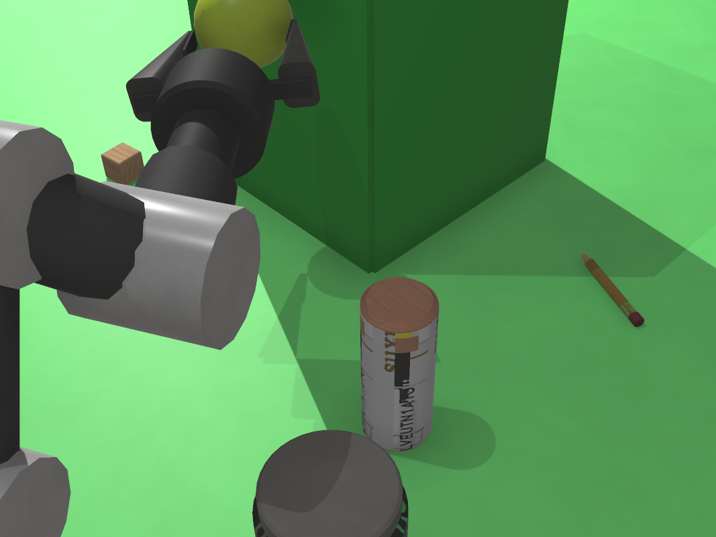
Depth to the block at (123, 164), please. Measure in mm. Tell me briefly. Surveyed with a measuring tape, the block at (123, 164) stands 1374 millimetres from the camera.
In camera coordinates, the block at (123, 164) has a depth of 1374 millimetres.
